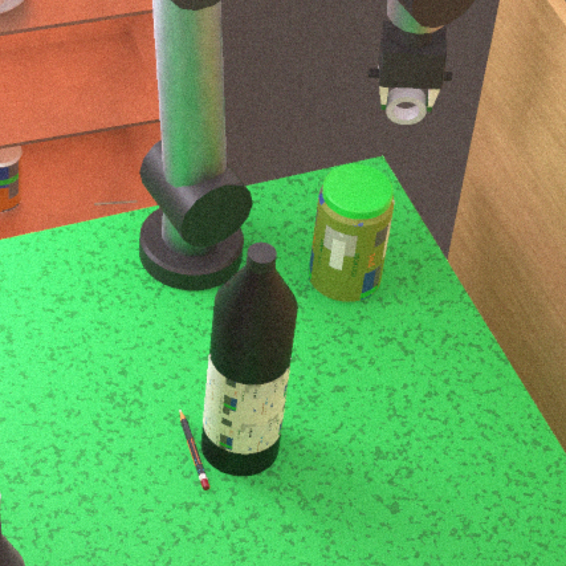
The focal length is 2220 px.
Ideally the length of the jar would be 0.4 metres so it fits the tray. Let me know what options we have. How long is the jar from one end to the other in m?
0.17 metres.
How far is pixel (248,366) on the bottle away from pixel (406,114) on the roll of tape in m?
0.52 metres.
